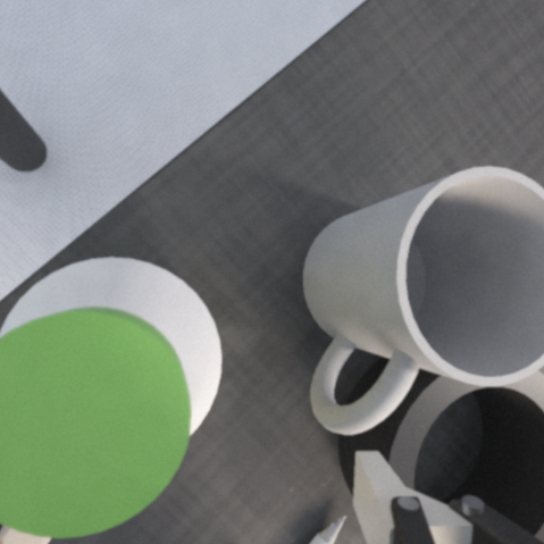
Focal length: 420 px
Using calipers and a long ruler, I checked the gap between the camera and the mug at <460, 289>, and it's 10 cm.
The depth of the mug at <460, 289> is 10 cm.
